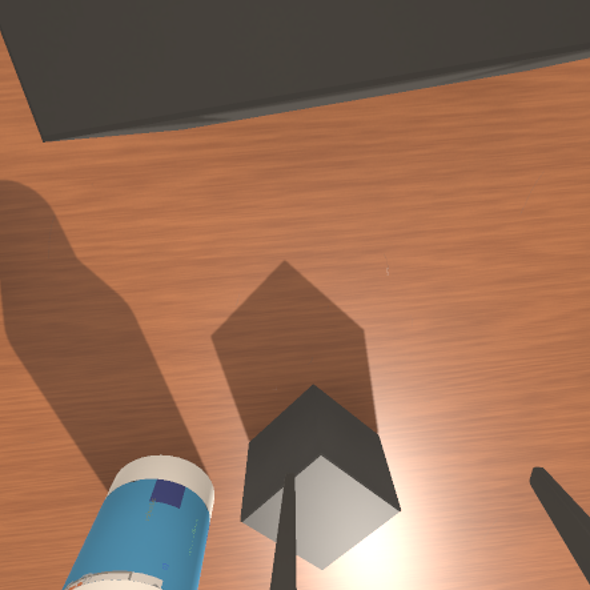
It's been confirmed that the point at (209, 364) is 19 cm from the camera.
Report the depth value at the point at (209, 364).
19 cm
